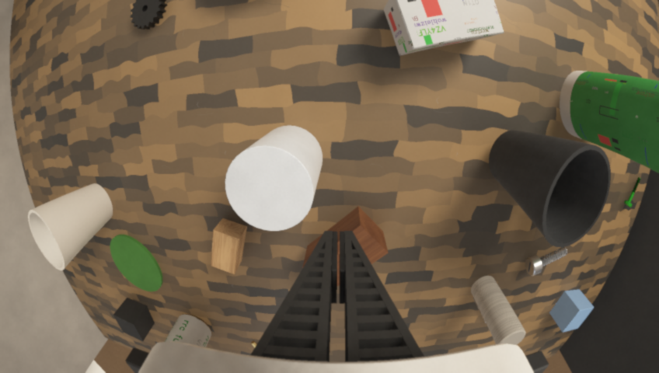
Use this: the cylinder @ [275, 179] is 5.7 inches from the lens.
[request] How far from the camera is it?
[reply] 5.7 inches.
